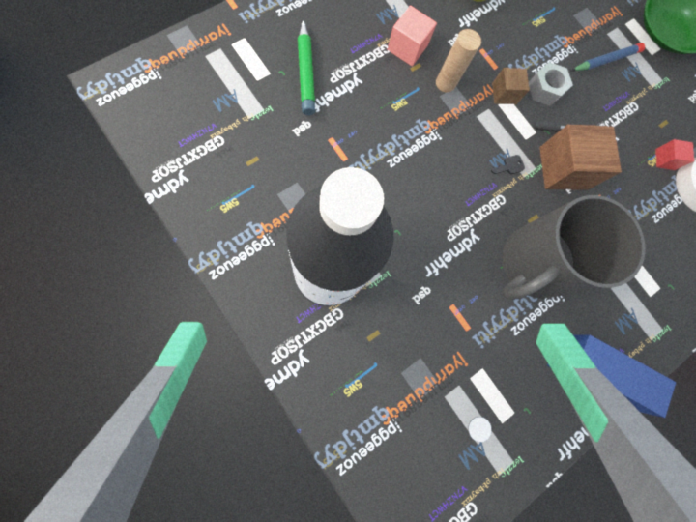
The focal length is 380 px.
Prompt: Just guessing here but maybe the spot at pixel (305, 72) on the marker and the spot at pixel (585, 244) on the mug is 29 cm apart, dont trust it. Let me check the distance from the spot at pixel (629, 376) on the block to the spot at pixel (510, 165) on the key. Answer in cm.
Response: I get 24.2 centimetres.

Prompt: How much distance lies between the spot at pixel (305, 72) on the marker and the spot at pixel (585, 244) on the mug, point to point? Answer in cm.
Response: About 34.8 centimetres, straight-line.

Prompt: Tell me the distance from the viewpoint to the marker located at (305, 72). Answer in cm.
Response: It's about 41.7 centimetres away.

